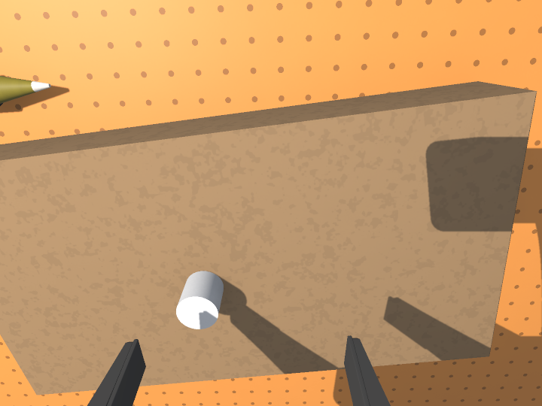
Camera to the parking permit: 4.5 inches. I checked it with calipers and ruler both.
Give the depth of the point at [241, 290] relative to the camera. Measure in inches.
6.4 inches

